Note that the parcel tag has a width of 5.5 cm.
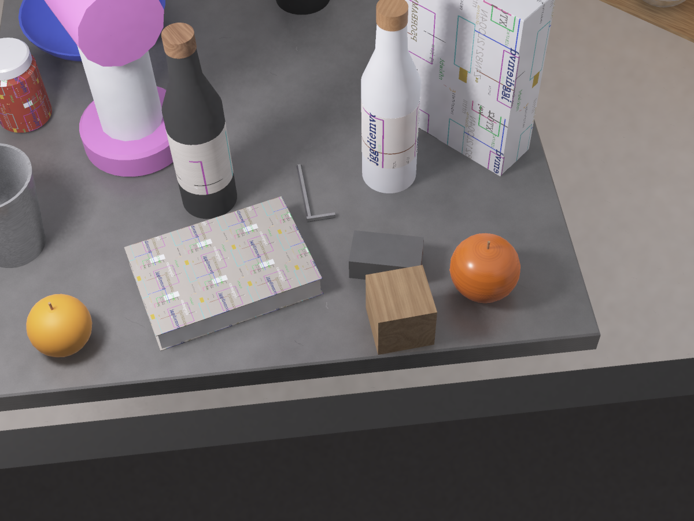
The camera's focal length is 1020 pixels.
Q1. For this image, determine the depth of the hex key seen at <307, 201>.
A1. Approx. 110.2 cm.

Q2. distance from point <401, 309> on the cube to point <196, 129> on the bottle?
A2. Approx. 26.5 cm.

